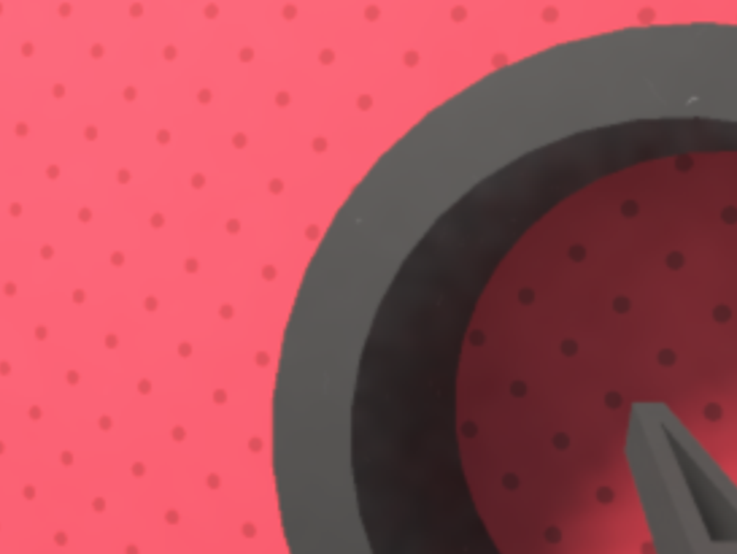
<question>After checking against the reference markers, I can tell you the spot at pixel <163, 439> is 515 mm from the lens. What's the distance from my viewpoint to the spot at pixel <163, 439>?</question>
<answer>515 mm</answer>
